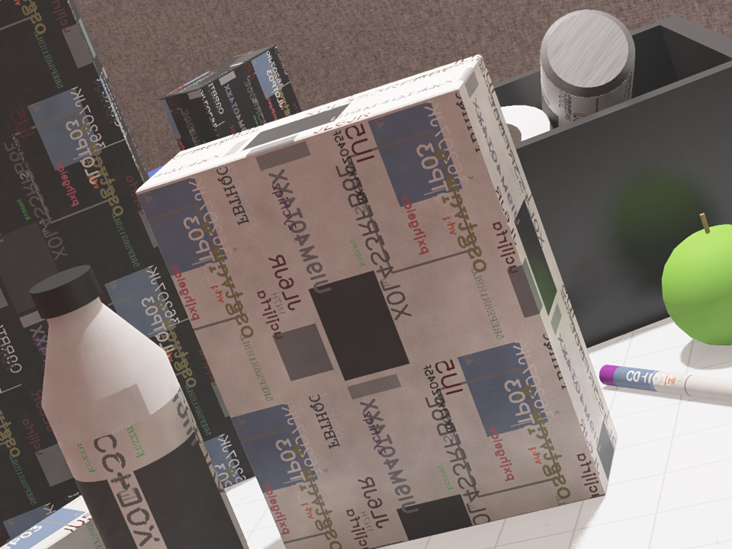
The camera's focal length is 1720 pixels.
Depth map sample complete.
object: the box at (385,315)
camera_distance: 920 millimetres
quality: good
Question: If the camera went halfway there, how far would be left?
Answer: 460 millimetres

